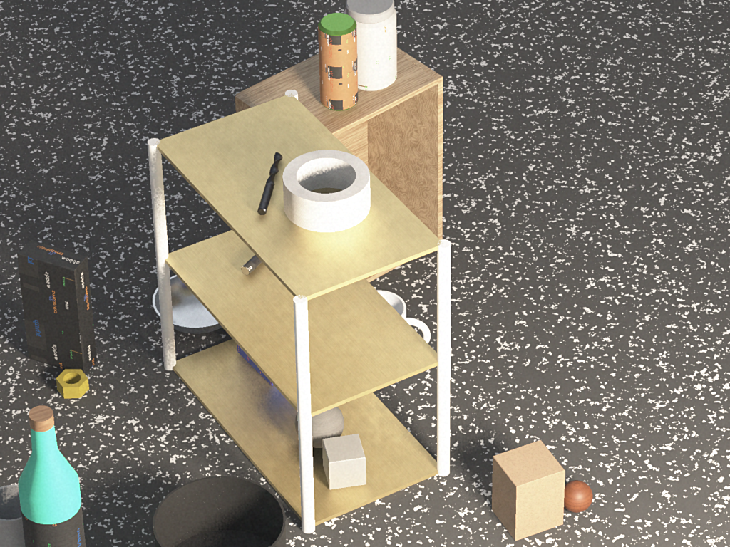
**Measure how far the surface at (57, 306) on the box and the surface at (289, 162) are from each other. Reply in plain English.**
In the real scene, the surface at (57, 306) on the box and the surface at (289, 162) are separated by 0.43 meters, point to point.

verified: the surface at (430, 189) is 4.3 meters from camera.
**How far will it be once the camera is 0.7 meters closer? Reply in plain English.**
That comes to 3.6 meters.

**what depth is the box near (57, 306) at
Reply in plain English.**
The box near (57, 306) has a depth from the camera of 4.07 meters.

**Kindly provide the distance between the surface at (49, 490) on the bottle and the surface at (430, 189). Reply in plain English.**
Taking depth into account, the surface at (49, 490) on the bottle and the surface at (430, 189) are 0.9 meters apart.

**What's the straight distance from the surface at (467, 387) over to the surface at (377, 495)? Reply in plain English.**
The Euclidean distance from the surface at (467, 387) to the surface at (377, 495) measures 0.26 meters.

